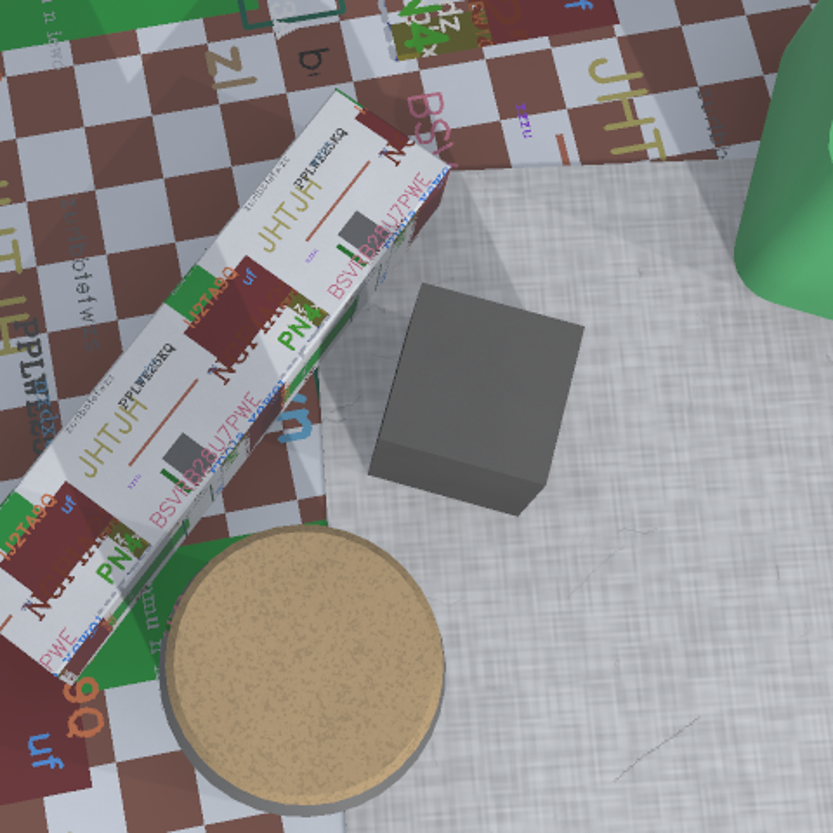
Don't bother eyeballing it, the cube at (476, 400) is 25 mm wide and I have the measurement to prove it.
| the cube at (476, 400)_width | 25 mm |
